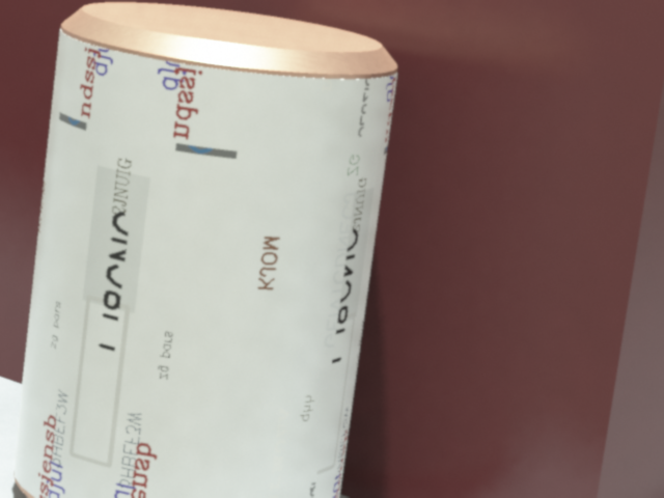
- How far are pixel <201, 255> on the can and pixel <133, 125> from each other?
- approx. 3 cm
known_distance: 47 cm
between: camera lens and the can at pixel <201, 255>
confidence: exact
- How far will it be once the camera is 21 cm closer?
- 26 cm
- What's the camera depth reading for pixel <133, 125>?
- approx. 46.9 cm
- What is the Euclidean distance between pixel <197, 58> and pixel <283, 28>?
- approx. 4.8 cm
